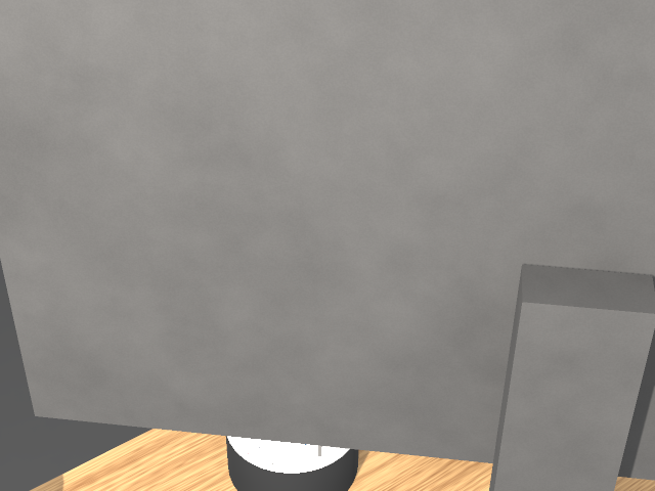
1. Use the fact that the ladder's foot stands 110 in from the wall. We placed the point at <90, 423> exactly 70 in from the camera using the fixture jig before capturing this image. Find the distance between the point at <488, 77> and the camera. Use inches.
18.9
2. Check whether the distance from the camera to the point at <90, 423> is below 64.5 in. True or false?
False
